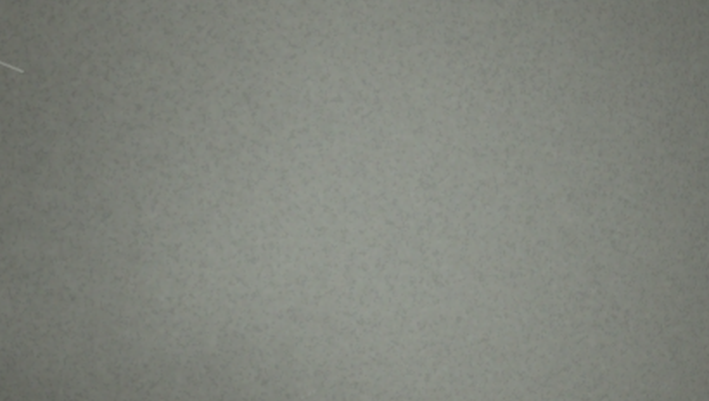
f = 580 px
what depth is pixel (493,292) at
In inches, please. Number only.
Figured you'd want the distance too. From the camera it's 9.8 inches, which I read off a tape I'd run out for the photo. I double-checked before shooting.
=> 9.8
